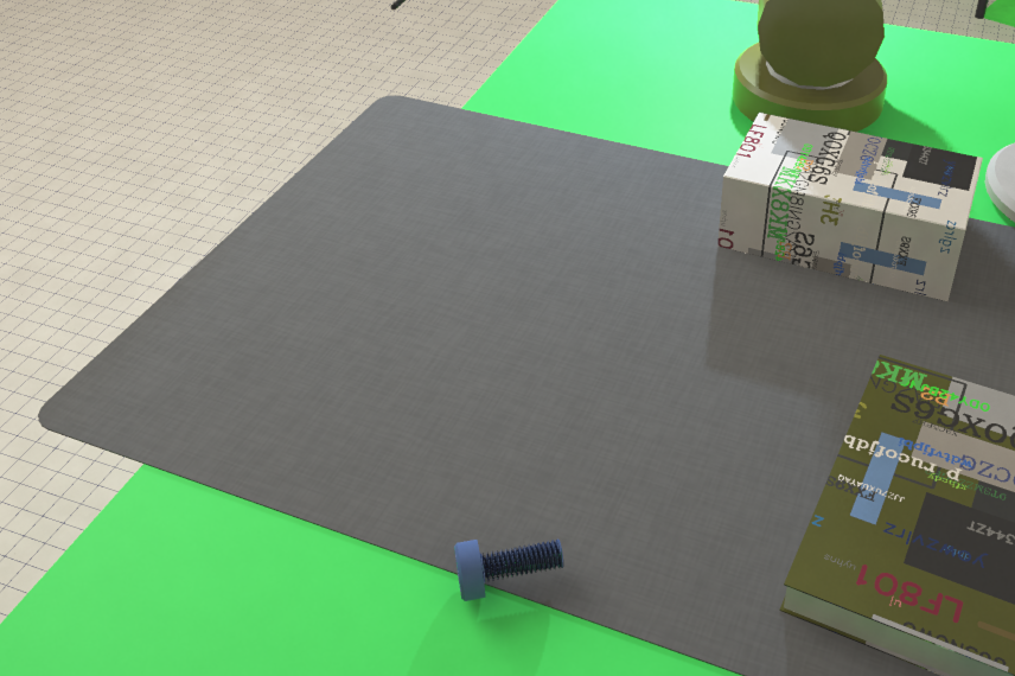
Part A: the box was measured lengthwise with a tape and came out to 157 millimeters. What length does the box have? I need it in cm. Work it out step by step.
Physical span: about 15.7 cm (from the question)
No estimate is needed, so the answer is 15.7 cm.
